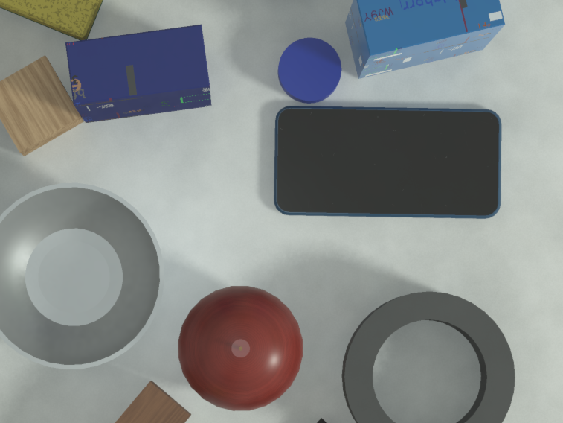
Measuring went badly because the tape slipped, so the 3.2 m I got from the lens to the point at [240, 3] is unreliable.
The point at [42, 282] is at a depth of 2 m.
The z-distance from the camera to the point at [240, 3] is 2 m.
